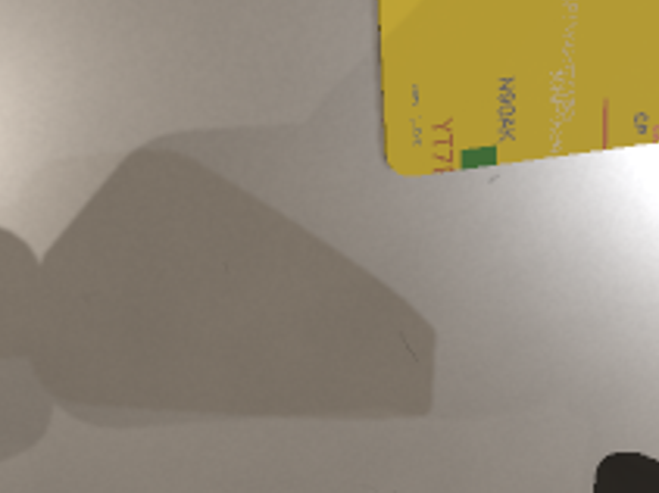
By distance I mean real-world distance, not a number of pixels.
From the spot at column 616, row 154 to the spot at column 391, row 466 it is 5.1 cm.
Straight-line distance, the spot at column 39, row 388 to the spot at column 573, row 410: 7.2 cm.
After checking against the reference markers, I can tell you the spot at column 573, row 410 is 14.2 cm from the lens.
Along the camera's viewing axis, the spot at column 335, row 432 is 13.5 cm out.
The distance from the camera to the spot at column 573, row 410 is 14.2 cm.
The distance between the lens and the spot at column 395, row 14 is 11.4 cm.
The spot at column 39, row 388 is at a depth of 12.3 cm.
